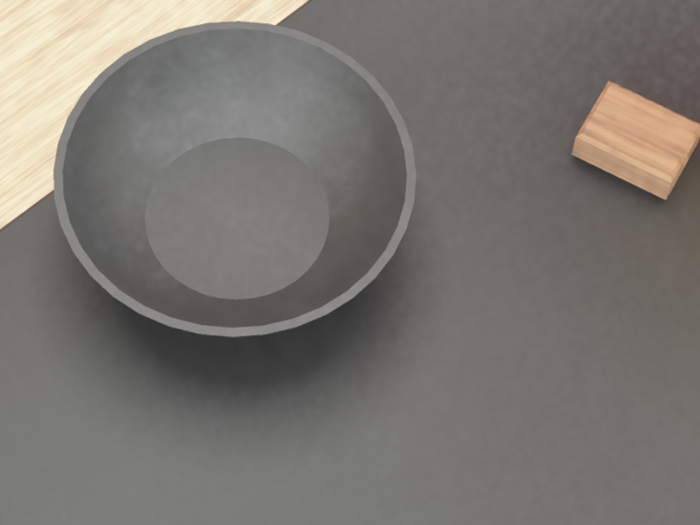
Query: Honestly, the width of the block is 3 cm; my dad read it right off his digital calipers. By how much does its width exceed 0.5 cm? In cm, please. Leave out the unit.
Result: 2.5
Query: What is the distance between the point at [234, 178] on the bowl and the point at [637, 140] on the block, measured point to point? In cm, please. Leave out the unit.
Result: 11.2
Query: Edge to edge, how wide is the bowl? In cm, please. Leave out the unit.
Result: 9.5
